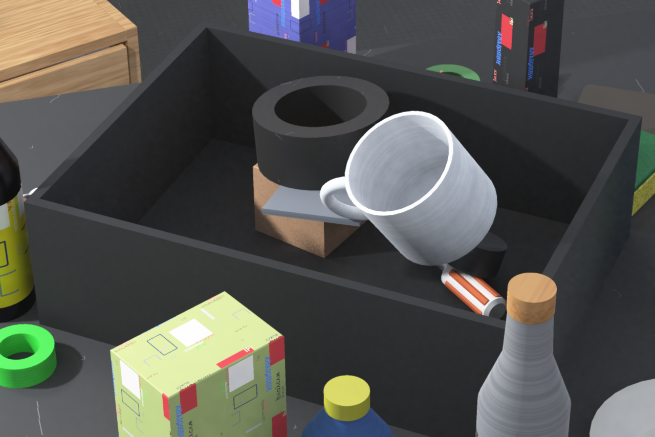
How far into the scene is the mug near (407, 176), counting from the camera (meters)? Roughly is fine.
Roughly 1.43 meters

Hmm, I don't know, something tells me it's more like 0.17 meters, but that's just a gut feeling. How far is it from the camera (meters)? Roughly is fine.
Roughly 1.43 meters

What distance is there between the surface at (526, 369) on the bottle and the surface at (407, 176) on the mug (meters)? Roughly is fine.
Roughly 0.32 meters

